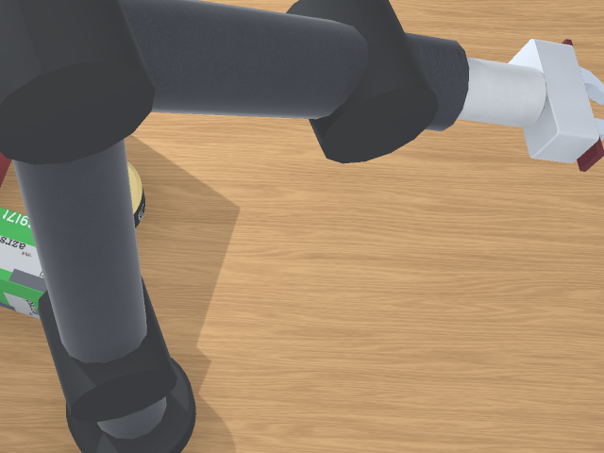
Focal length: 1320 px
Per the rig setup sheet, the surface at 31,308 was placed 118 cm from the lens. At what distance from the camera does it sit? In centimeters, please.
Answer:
118 cm
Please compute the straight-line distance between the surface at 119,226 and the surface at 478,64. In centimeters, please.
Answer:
28 cm
